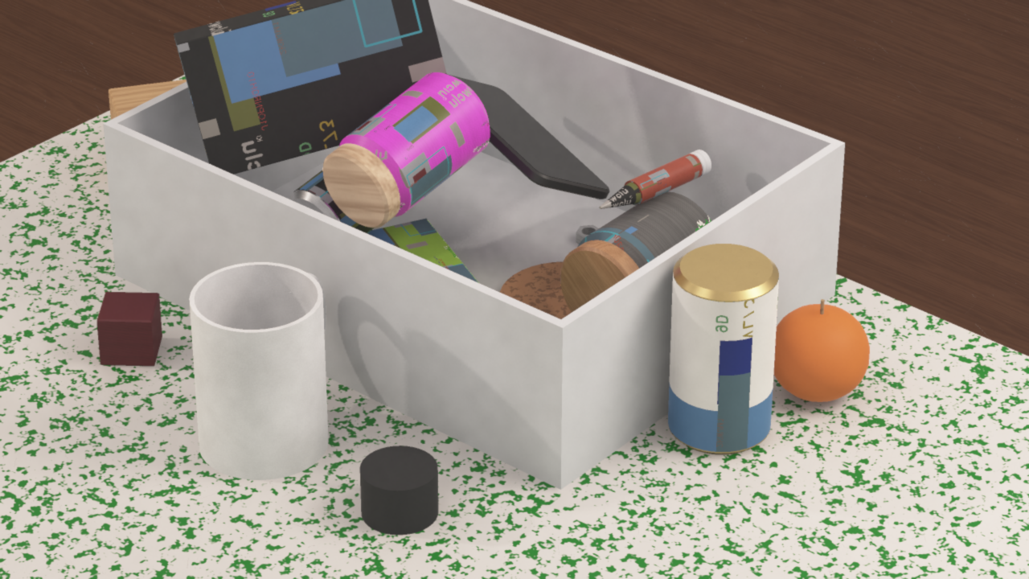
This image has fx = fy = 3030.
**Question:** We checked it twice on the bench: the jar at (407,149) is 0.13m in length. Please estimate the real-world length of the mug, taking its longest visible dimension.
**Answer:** 0.15m

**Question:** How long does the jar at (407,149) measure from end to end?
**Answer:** 0.13m

